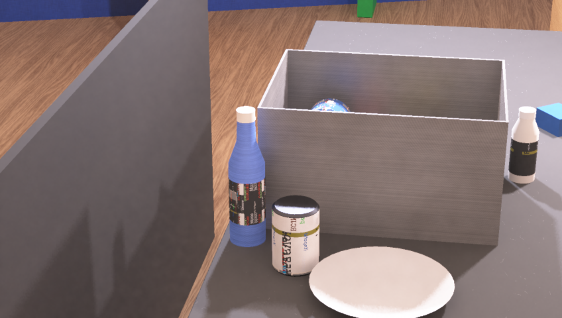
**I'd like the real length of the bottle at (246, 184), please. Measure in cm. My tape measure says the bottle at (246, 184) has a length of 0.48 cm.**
I think there's been a mix-up: it looks like 24 cm, not 0.48 cm.

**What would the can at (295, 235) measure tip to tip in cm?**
13 cm

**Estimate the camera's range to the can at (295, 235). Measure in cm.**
173 cm

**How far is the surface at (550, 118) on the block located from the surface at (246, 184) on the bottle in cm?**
78 cm

